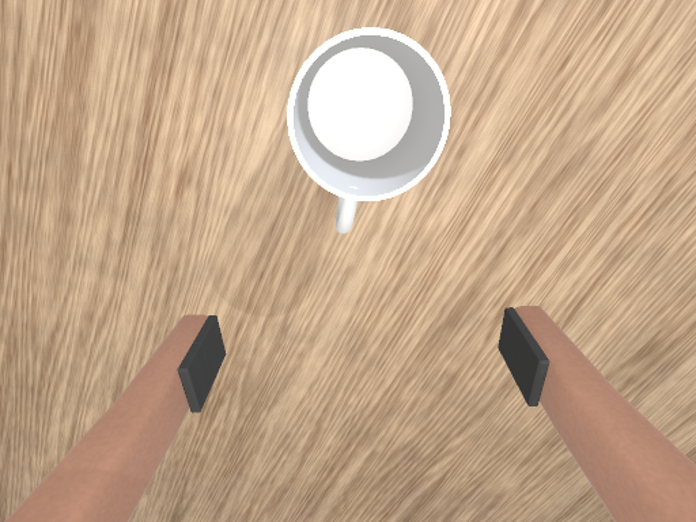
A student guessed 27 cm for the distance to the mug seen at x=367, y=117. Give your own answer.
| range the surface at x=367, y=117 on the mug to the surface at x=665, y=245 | 29.9 cm |
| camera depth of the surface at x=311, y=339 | 38.7 cm |
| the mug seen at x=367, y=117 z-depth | 28.8 cm |
